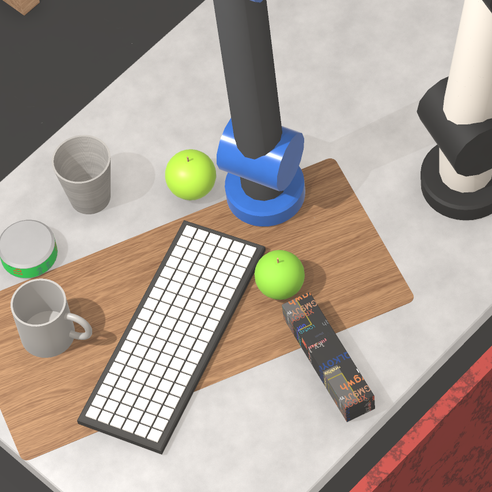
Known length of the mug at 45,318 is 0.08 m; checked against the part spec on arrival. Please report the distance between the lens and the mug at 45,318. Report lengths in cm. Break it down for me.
Physical span ≈ 8.0 cm, as given
Edges: (26, 282), (65, 350)
Span in pixels = √((65 - 26)² + (350 - 282)²) = 78 px
Focal length ≈ 2130 px
Distance from the camera = focal length × physical span / span in pixels = 2130 × 8.0 / 78 = 218.5 cm
